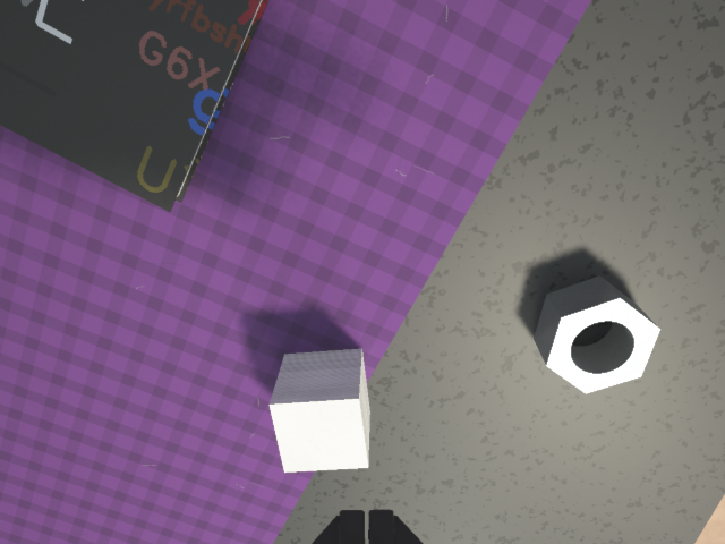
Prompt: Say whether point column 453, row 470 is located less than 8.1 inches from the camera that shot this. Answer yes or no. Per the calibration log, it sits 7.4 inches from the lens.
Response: yes

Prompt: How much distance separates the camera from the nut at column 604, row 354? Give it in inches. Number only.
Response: 6.2

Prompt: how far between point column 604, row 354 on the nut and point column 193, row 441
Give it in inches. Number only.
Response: 5.6

